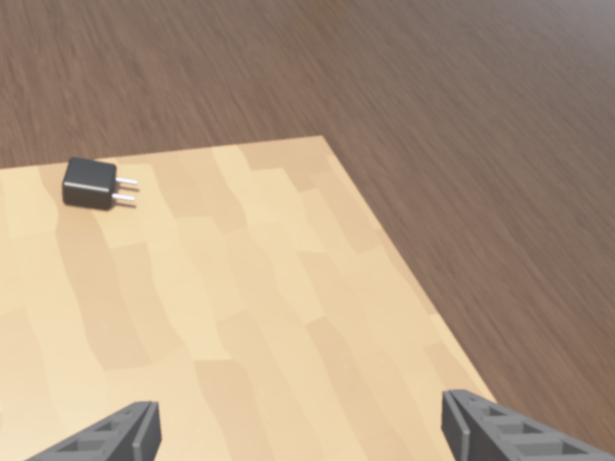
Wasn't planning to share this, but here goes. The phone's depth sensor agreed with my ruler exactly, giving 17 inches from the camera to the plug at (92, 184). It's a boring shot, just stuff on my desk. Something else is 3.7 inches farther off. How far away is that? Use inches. It works out to 20.7 inches.
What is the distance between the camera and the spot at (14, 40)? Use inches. The camera is 60.1 inches from the spot at (14, 40).
